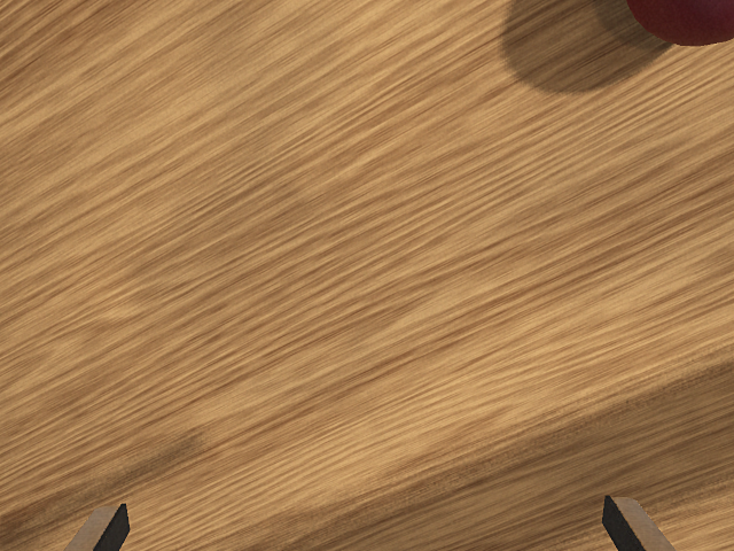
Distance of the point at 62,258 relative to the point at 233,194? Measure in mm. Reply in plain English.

It's about 69 millimetres.

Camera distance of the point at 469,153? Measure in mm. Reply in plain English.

Somewhere near 189 millimetres.

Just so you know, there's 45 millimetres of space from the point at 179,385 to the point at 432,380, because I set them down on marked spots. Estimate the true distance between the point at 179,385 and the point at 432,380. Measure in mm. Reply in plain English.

45 millimetres, as you mentioned.

